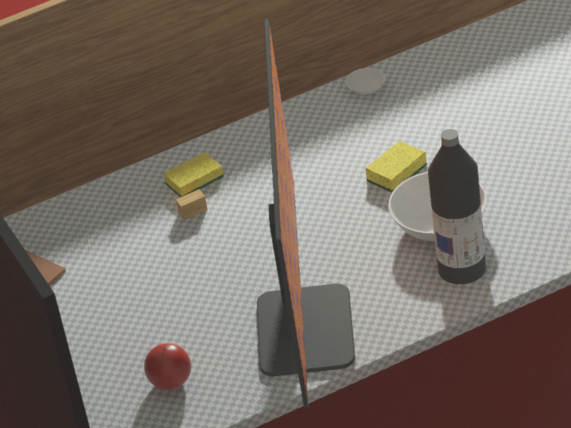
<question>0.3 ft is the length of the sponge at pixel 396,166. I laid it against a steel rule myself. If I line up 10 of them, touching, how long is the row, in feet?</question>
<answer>3 ft.</answer>
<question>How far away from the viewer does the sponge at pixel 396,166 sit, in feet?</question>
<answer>11 ft.</answer>
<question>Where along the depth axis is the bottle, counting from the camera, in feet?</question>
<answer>10.1 ft.</answer>
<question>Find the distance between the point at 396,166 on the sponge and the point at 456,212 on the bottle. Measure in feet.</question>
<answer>1 ft.</answer>
